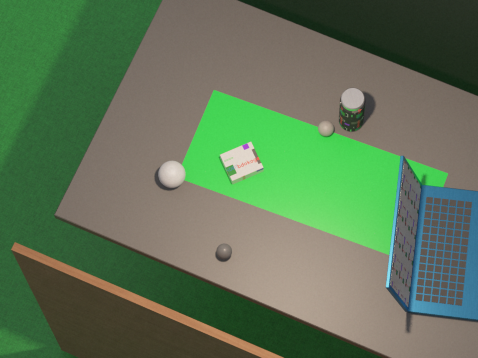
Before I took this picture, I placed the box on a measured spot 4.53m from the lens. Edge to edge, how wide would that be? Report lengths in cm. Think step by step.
Distance from the camera ≈ 453.0 cm, as given
Opposite edges: (225, 169), (257, 156)
Size in the image = sqrt((257 - 225)^2 + (169 - 156)^2) = 35 px
Focal length ≈ 1850 px
Real size = distance from the camera * size in the image / focal length = 453.0 * 35 / 1850 = 8.6 cm
